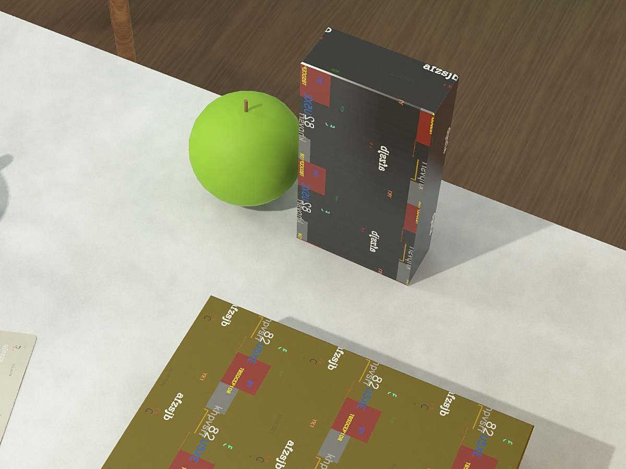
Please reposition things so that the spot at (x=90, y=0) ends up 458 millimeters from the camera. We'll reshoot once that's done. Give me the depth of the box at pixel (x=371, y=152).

approx. 704 millimeters

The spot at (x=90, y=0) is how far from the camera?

approx. 2297 millimeters

